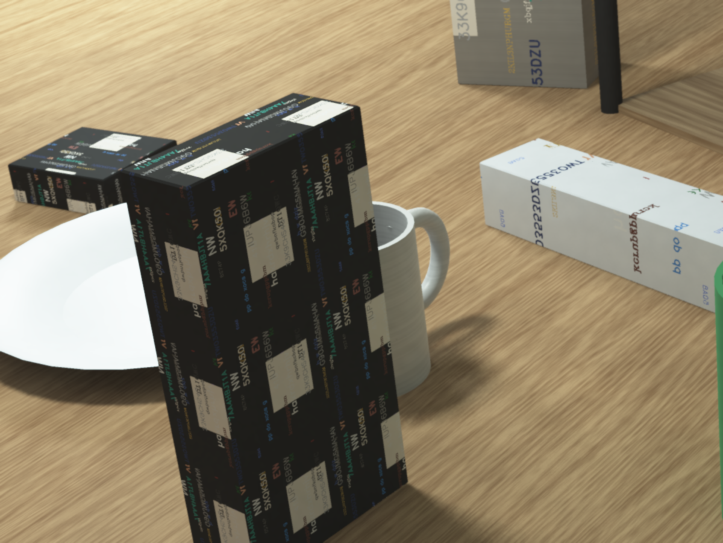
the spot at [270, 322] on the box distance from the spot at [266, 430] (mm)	44
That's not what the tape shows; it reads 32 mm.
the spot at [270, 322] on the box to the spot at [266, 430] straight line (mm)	32
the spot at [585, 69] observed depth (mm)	824
